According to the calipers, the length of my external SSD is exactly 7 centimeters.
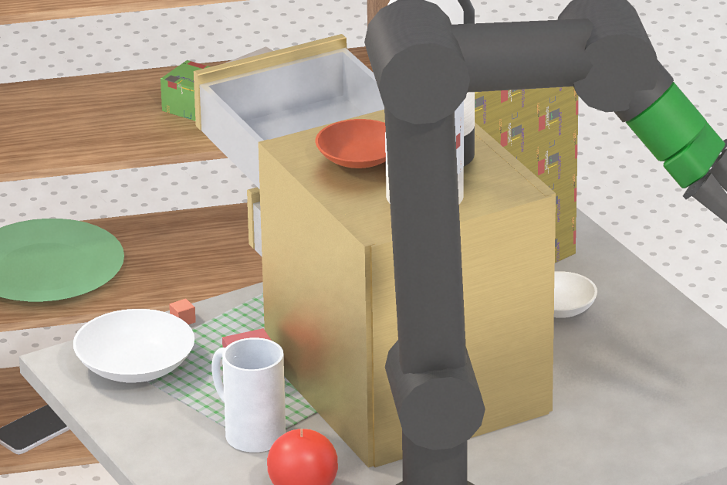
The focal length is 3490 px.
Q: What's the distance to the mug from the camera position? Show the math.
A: True size ~ 13.0 cm
Opposite edges: (246, 338), (250, 451)
Size in pixels = sqrt((250 - 246)**2 + (451 - 338)**2) = 113 px
Depth = focal length * true size / size in pixels = 3490 * 13.0 / 113 = 401.5 cm
